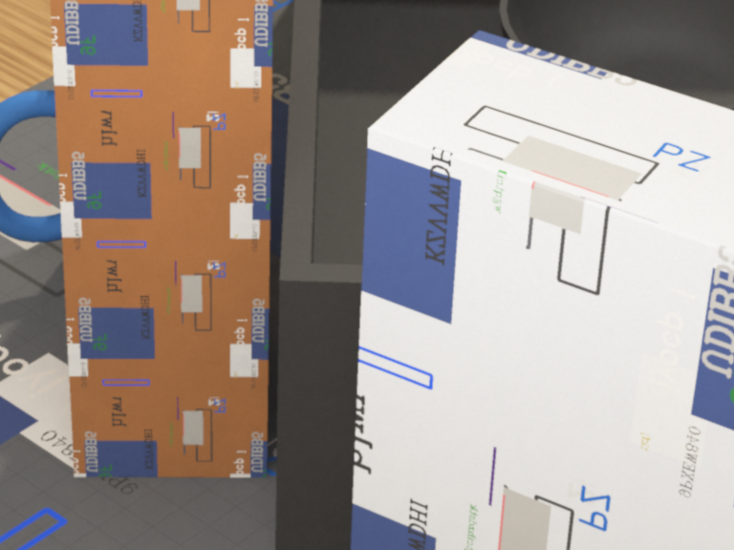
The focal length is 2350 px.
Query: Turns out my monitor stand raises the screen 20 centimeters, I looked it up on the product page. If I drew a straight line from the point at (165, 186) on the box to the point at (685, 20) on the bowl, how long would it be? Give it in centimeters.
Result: I'd say 38 centimeters.
